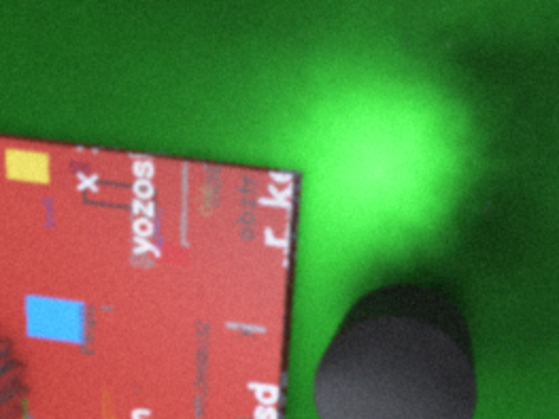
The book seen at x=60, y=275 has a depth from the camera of 0.195 m.
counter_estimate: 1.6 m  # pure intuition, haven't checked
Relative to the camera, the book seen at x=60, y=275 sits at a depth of 0.195 m.
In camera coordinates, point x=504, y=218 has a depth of 0.163 m.
